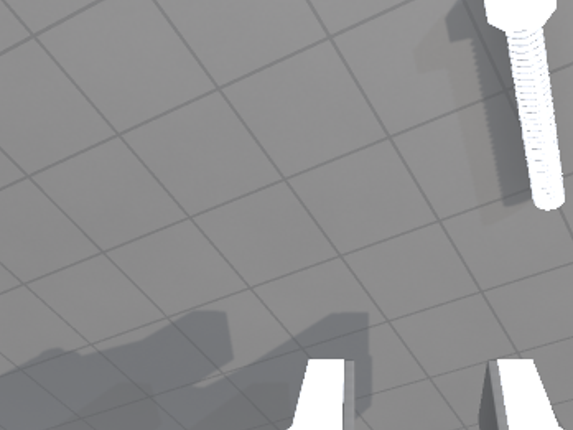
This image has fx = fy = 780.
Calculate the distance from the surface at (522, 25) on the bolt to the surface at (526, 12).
2 mm
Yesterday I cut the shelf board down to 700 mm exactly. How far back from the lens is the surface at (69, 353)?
197 mm
